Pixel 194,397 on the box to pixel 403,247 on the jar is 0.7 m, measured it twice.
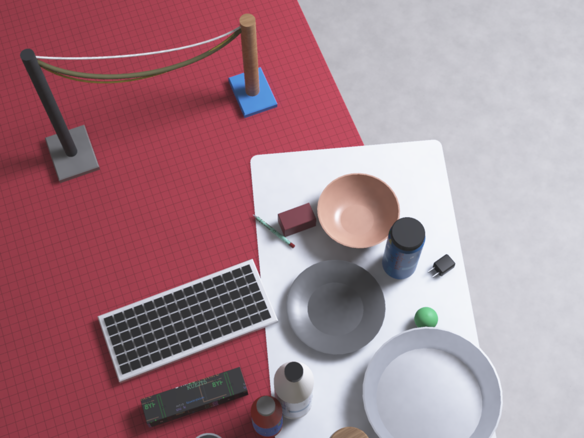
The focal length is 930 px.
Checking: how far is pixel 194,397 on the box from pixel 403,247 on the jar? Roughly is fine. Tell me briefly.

Straight line: 0.7 m.

